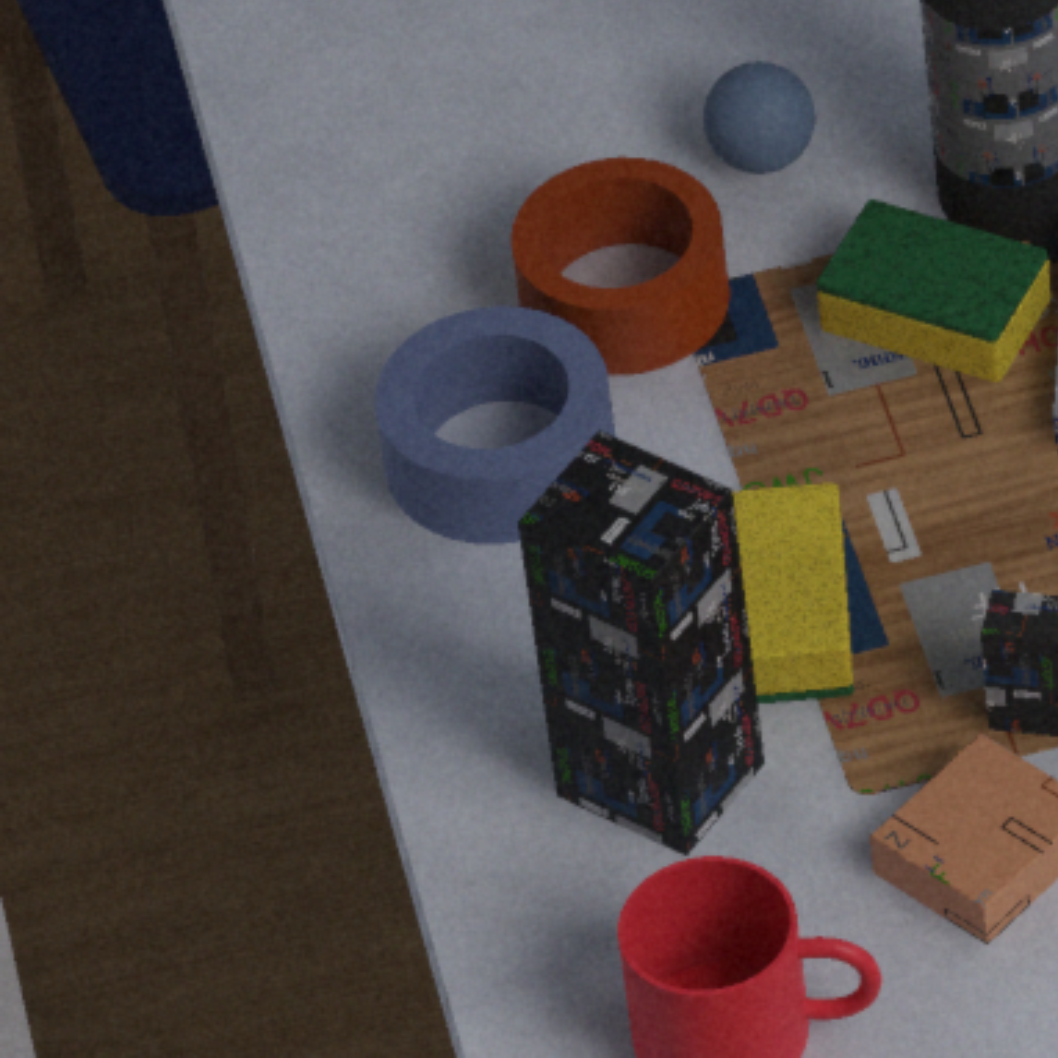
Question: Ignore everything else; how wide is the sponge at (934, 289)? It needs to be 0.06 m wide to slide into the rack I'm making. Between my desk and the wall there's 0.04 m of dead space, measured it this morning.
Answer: Approx. 0.07 m

